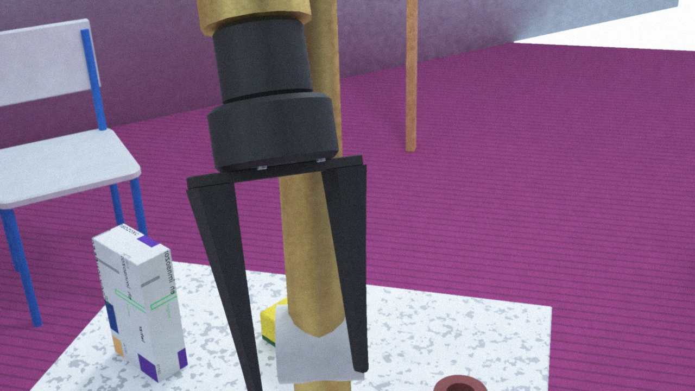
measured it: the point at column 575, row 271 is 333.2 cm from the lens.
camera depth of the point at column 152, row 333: 108.4 cm
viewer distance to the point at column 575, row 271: 333.2 cm
